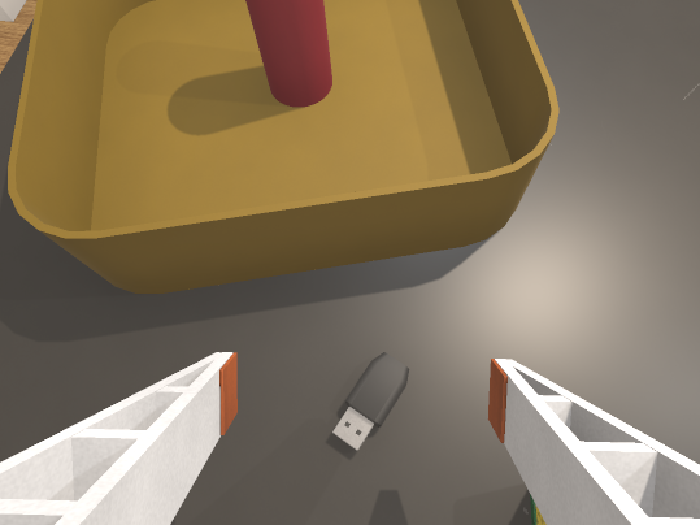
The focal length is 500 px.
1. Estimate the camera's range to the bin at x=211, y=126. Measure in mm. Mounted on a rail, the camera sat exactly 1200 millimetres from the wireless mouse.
267 millimetres.
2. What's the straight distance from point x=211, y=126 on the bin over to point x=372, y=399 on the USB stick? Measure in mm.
166 millimetres.
